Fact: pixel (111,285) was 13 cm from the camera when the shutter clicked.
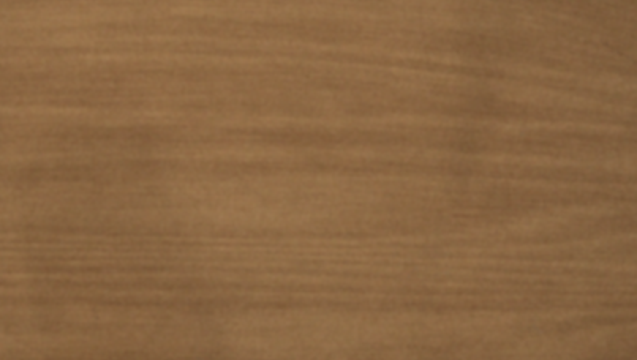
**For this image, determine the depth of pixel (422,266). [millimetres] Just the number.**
141

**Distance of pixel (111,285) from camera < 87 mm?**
No

